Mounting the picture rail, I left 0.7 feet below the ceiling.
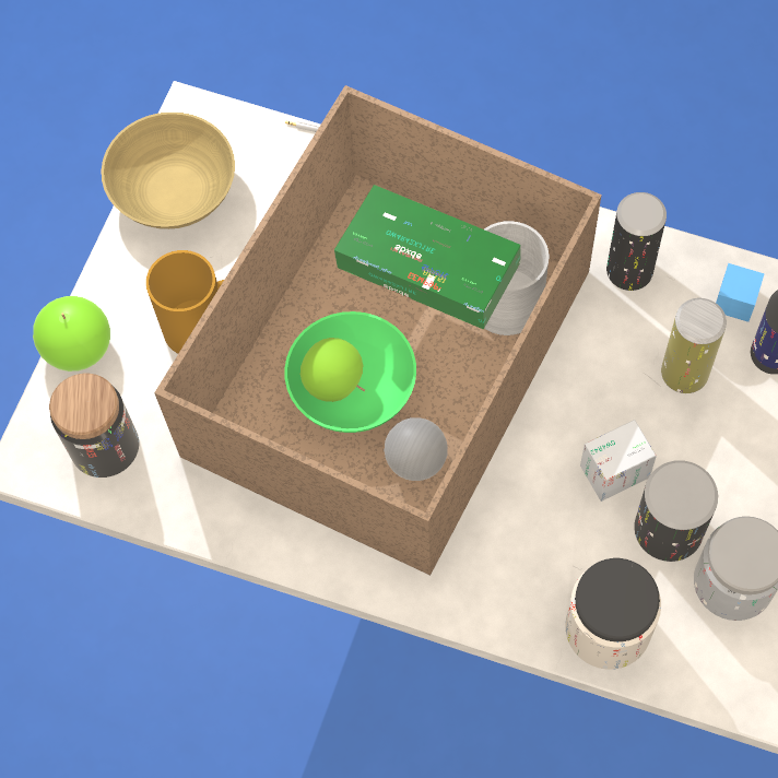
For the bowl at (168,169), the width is 0.5 feet.
